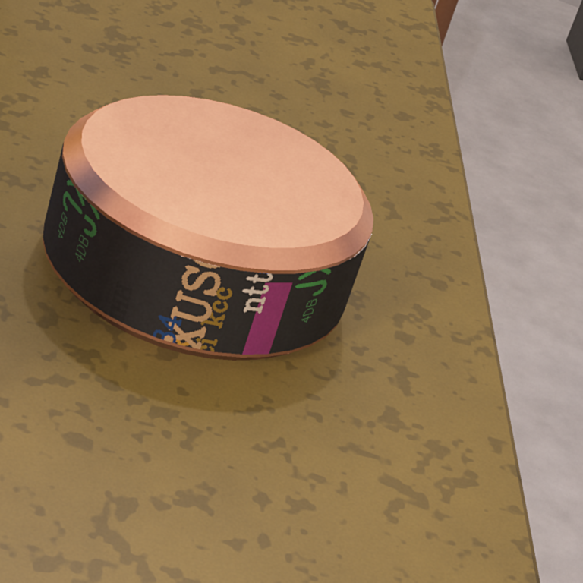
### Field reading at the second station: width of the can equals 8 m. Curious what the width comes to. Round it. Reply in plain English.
That 8 m doesn't fit this picture. I'd estimate 8 cm.

